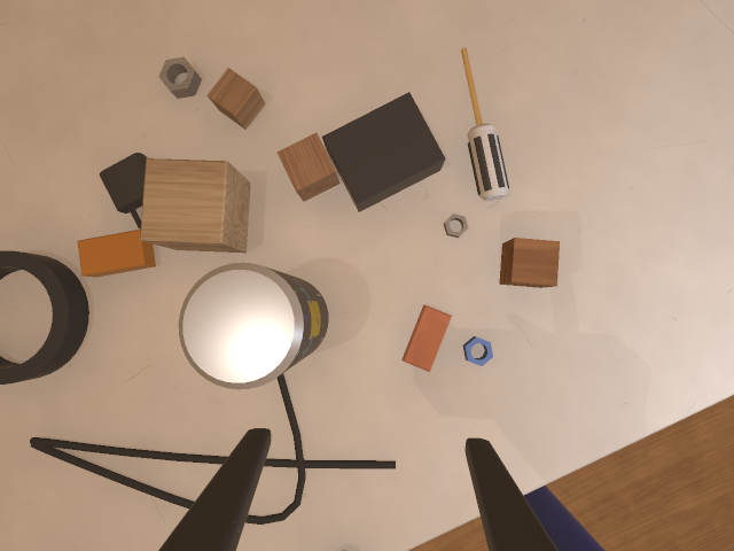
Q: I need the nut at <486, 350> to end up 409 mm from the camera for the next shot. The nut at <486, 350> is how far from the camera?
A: 336 mm
